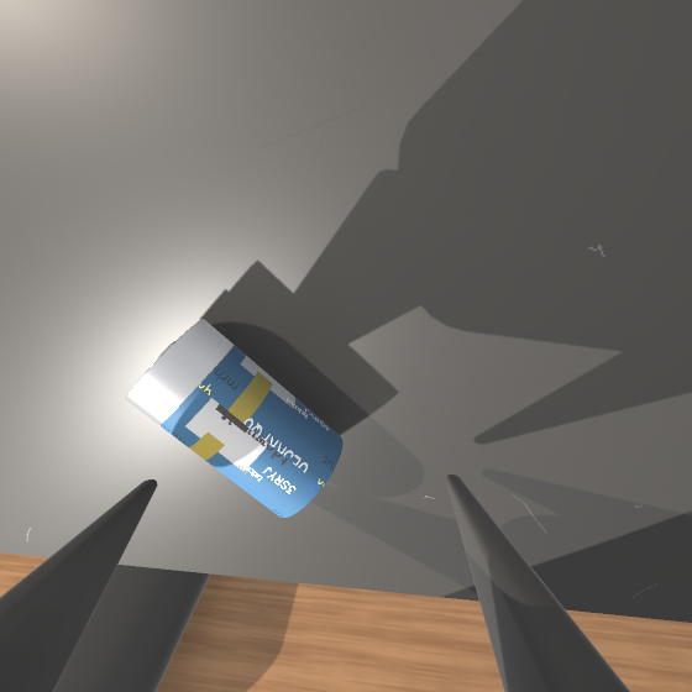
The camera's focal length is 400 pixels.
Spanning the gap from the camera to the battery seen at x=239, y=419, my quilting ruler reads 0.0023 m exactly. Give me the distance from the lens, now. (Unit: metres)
About 0.115 m, going by the photo. Is 0.0023 m a typo?
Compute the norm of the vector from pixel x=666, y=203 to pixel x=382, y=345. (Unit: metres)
0.083 m
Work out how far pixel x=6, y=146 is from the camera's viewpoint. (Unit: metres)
0.119 m
